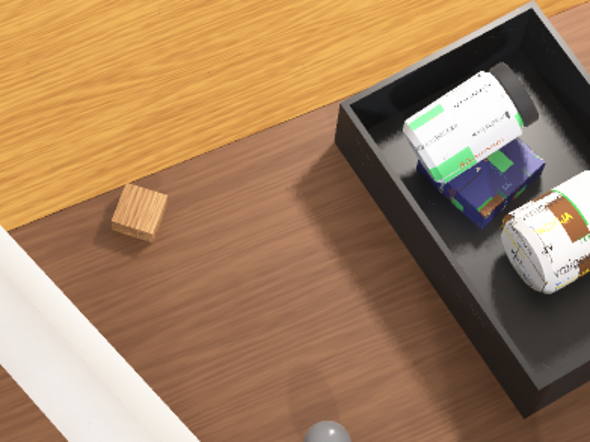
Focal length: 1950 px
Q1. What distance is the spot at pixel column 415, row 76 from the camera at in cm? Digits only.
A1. 169.4

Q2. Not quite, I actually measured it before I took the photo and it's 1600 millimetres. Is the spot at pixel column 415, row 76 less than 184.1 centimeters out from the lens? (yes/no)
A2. yes

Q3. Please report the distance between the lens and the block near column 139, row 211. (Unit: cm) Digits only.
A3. 158.3

